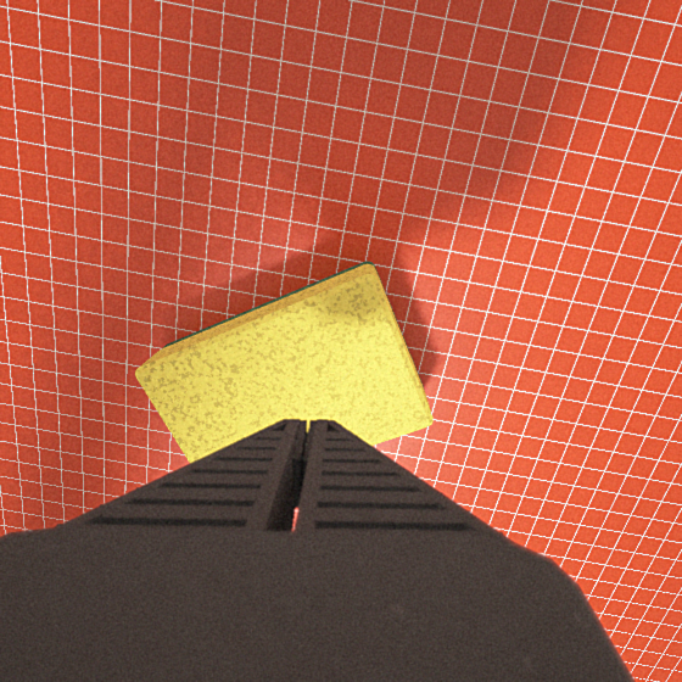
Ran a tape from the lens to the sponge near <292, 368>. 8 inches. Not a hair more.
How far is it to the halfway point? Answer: 4 inches
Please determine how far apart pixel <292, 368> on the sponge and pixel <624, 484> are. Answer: ~8.2 inches
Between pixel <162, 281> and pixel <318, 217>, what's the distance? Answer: ~3.5 inches
